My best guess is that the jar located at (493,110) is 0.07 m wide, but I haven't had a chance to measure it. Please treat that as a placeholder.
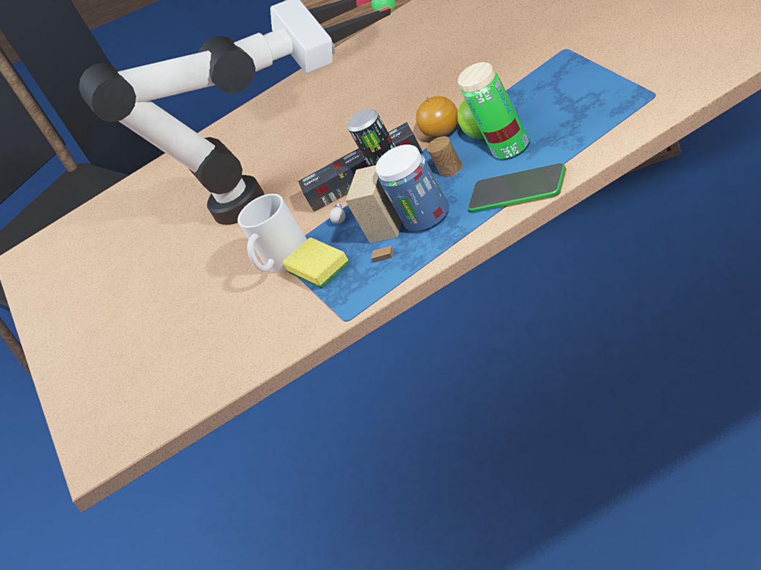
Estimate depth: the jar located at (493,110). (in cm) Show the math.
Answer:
Physical size ≈ 5.9 cm
Edge pixels: (475, 119), (511, 102)
Apparent size = √((511 − 475)² + (119 − 102)²) = 40 px
Focal length ≈ 1760 px
Depth = focal length × physical size / apparent size = 1760 × 5.9 / 40 = 259.6 cm
